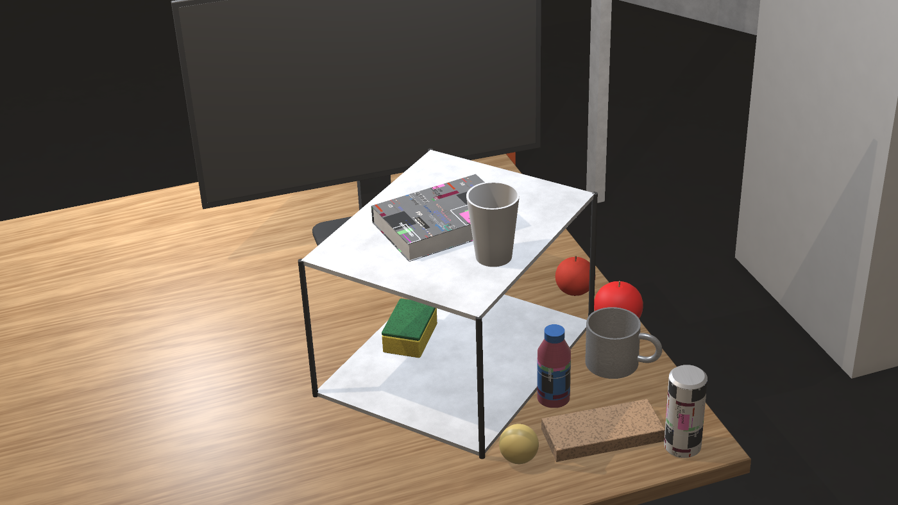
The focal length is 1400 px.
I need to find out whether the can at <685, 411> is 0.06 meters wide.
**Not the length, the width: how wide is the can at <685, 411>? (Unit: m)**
0.05 meters

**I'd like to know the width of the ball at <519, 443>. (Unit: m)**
0.06 meters

